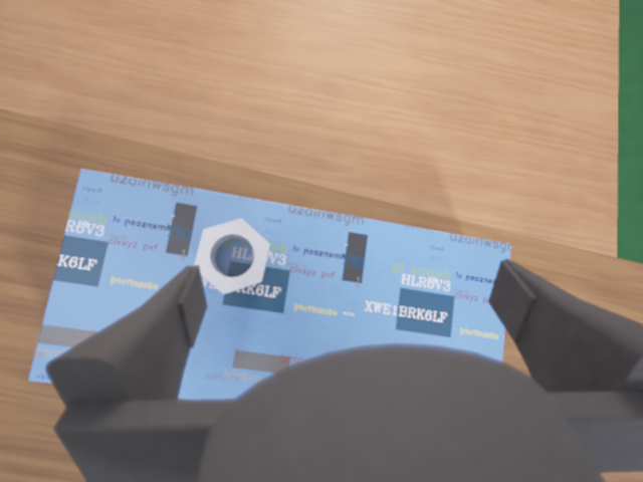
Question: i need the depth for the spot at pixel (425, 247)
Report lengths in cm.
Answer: 20.5 centimetres

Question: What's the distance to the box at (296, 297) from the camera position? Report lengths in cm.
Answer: 19.1 centimetres

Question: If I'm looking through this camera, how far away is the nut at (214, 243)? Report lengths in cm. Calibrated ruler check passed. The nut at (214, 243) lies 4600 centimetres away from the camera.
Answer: It looks closer to 17.2 centimetres, so I'd double-check that 4600 centimetres.

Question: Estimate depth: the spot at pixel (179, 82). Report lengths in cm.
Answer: 24.1 centimetres

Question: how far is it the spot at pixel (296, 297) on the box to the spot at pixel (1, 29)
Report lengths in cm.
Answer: 25.5 centimetres

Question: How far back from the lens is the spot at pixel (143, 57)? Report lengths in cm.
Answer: 23.9 centimetres

